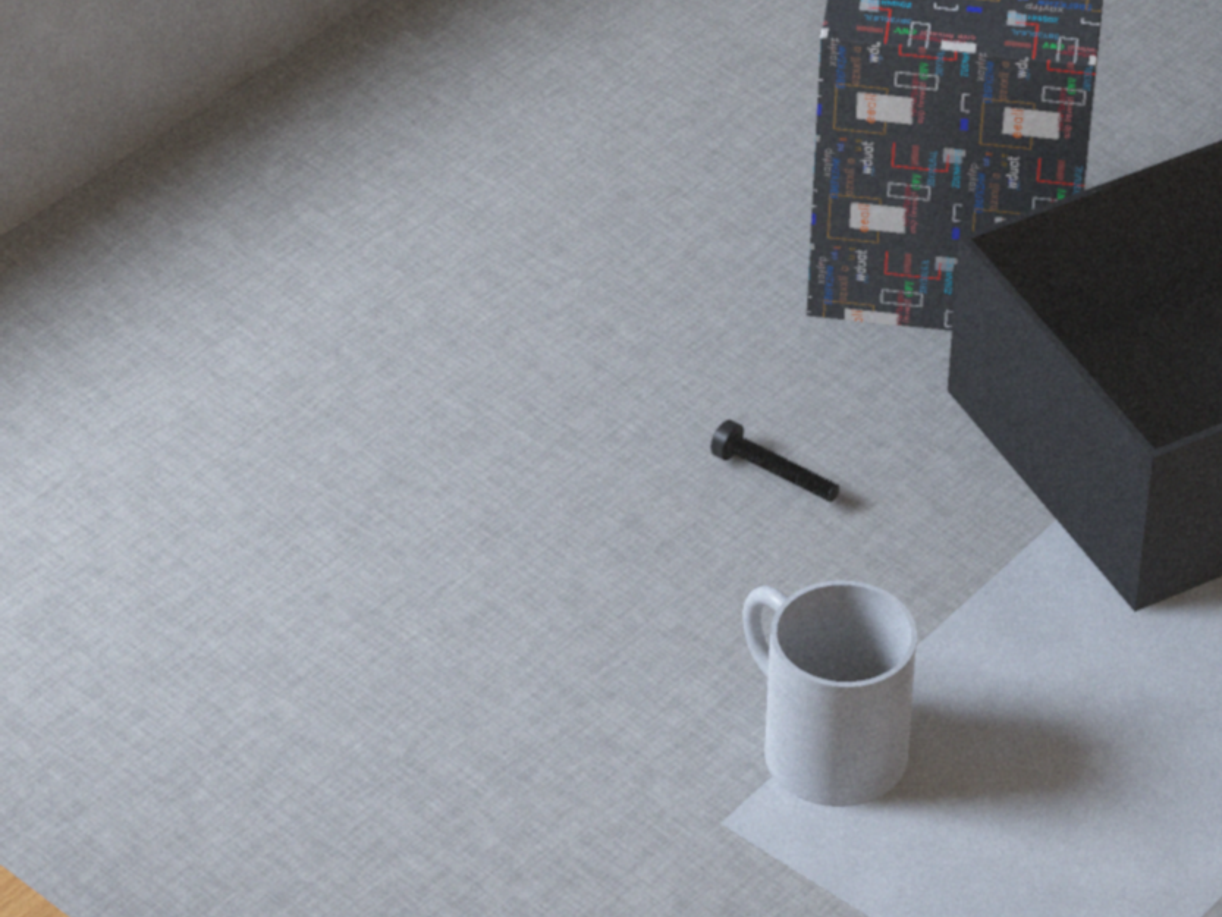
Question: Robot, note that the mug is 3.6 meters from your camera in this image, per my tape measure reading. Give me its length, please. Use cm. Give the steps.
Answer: Distance = 360.0 cm, as given
Opposite edges: (830, 581), (830, 806)
Size in pixels = 806 - 581 = 225 px
Focal length: about 5350 px
True size = distance * size in pixels / focal length = 360.0 * 225 / 5350 = 15.1 cm
